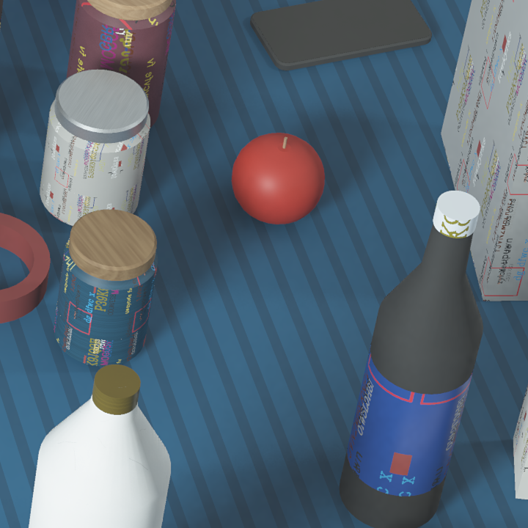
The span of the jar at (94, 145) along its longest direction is 0.11 m.
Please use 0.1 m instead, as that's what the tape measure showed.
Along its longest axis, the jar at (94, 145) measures 0.1 m.
